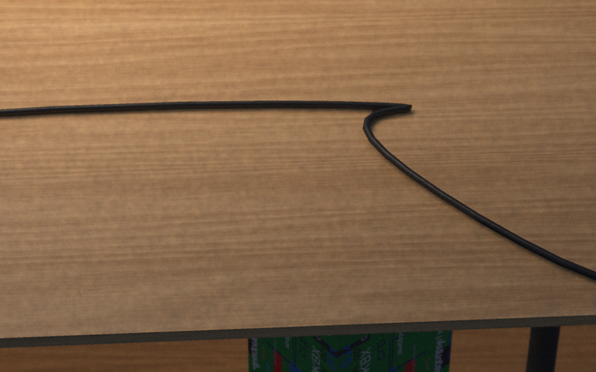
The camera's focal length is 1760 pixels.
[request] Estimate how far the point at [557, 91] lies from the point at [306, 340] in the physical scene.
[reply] 0.17 metres
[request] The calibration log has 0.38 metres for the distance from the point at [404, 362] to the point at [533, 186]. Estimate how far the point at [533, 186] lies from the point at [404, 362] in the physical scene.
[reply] 0.38 metres
